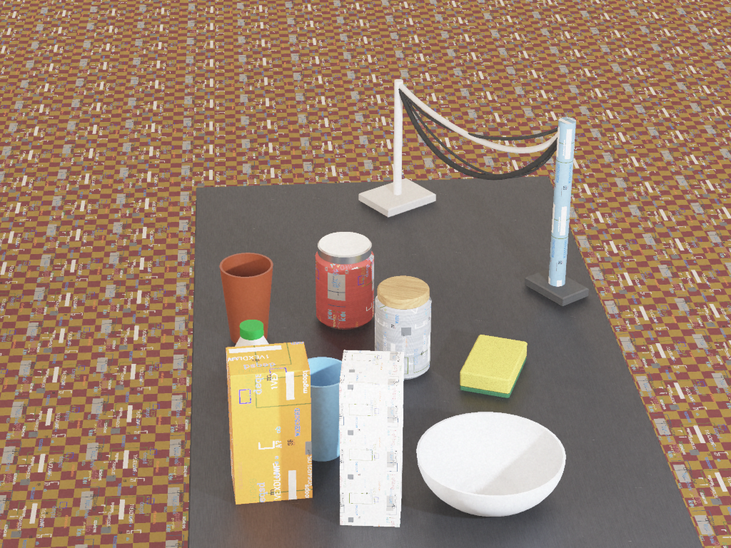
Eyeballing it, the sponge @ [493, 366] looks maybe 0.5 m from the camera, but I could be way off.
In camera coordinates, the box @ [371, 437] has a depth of 1.9 m.
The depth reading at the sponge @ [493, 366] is 2.2 m.
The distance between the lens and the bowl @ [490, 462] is 2 m.
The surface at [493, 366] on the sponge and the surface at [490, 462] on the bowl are 0.2 m apart.
